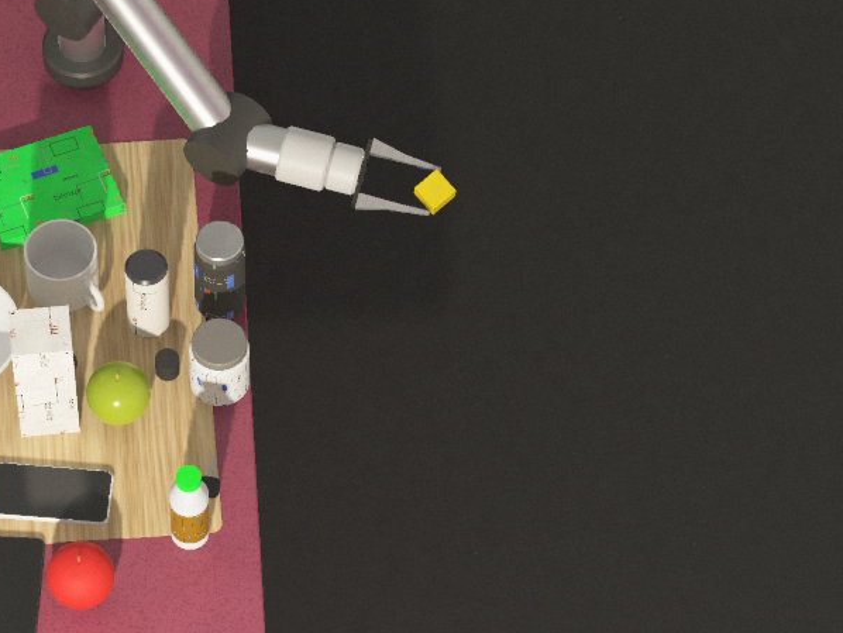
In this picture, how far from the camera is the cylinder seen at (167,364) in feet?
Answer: 12.7 feet.
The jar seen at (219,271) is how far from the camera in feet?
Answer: 12.5 feet.
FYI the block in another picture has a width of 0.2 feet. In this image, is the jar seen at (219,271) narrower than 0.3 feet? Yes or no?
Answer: Yes.
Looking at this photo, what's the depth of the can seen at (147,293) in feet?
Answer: 12.5 feet.
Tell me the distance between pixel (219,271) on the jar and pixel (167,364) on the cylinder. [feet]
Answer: 0.5 feet.
